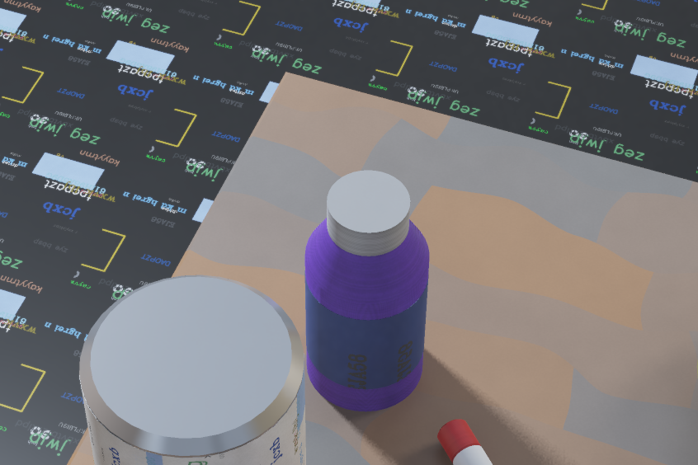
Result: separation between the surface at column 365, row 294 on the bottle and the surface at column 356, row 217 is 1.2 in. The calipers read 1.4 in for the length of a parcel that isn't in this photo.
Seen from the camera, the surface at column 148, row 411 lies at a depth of 23.6 in.
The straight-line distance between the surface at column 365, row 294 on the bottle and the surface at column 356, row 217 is 1.2 in.
